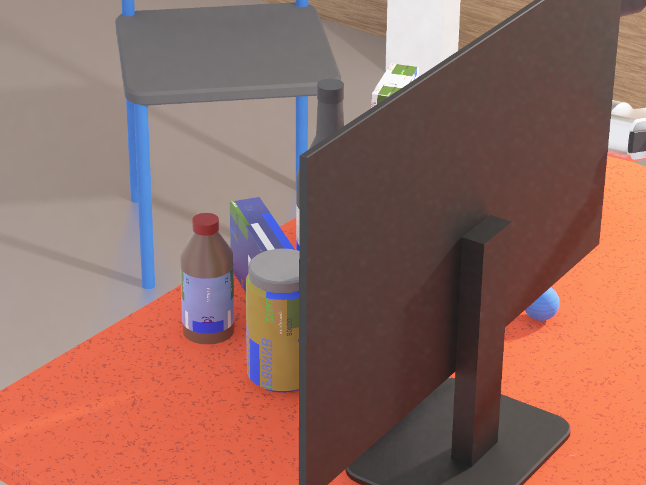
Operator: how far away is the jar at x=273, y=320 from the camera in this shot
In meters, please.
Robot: 2.12 m.
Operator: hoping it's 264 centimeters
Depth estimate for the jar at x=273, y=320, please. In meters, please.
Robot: 2.12 m.
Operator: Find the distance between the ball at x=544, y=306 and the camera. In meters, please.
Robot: 2.28 m.
